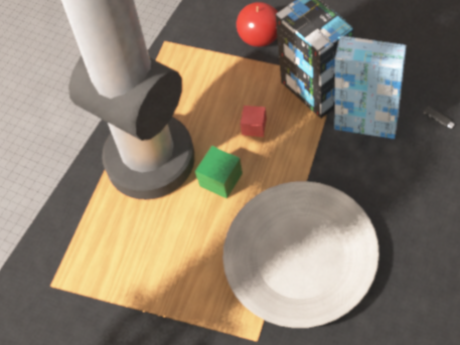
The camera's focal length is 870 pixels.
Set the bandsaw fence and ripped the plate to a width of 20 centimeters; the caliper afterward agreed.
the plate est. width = 20 centimeters
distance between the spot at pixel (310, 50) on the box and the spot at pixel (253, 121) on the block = 15 centimeters
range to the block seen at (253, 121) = 123.9 centimeters
